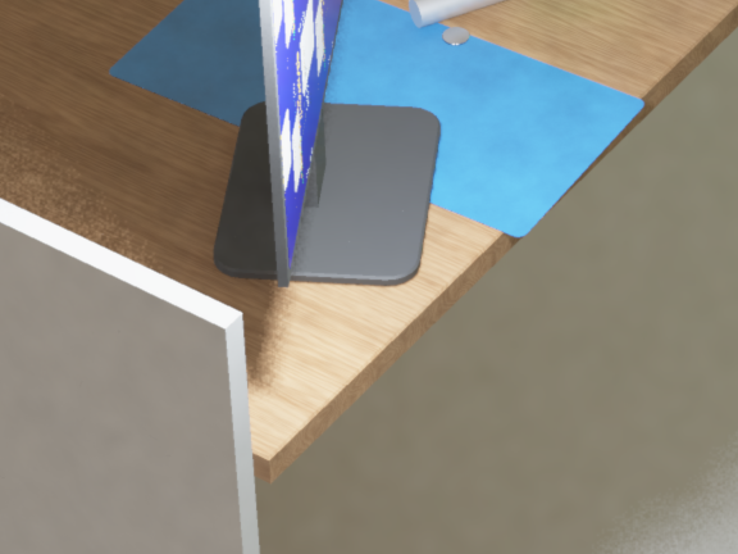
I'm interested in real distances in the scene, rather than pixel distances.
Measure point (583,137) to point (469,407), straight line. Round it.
86 cm
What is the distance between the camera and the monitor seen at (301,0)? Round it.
308 cm
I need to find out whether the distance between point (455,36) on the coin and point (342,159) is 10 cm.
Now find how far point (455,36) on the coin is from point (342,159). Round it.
20 cm
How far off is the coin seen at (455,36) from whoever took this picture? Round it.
351 cm
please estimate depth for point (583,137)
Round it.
341 cm
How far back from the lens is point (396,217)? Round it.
332 cm
